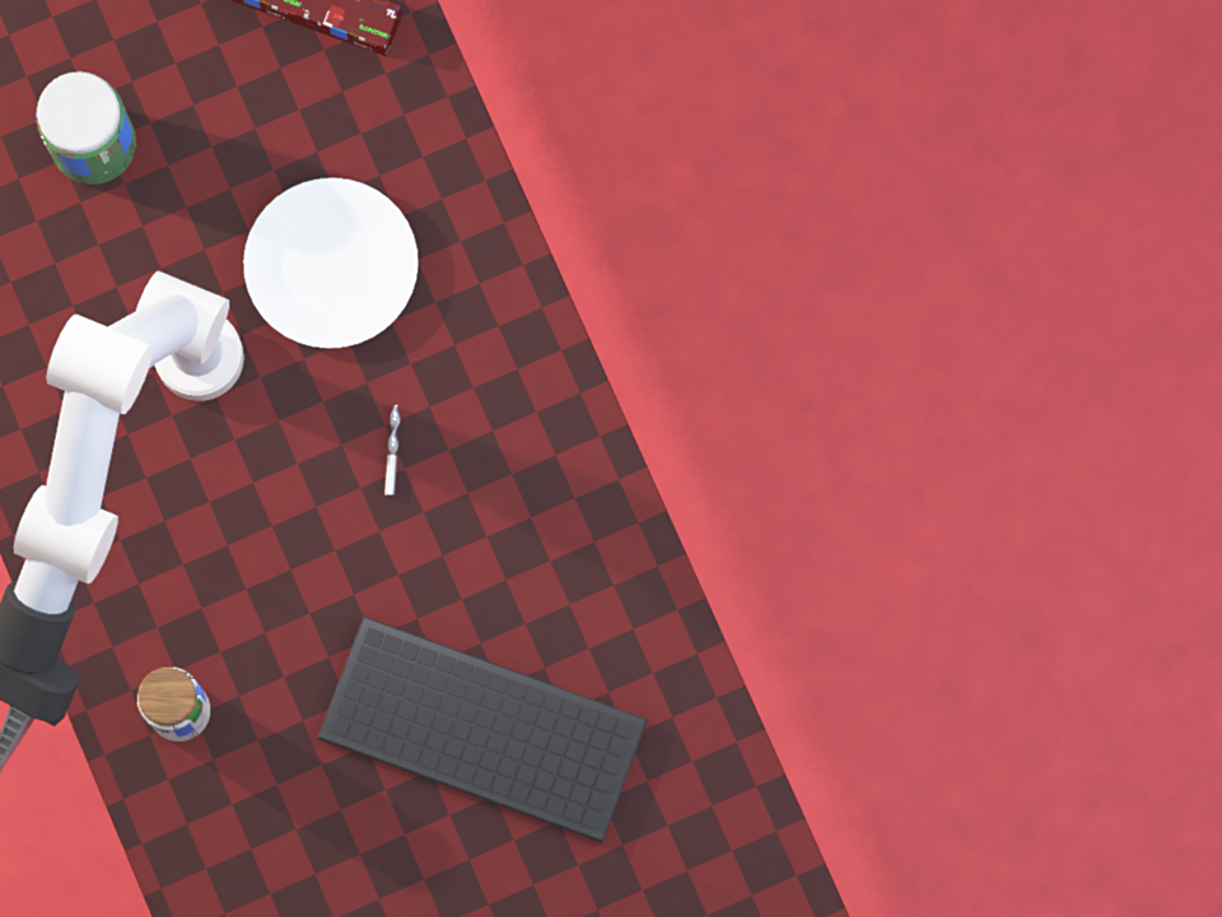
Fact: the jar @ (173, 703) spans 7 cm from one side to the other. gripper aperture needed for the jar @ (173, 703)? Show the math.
Physical size ≈ 7.0 cm, as given
Answer: 7.0 cm
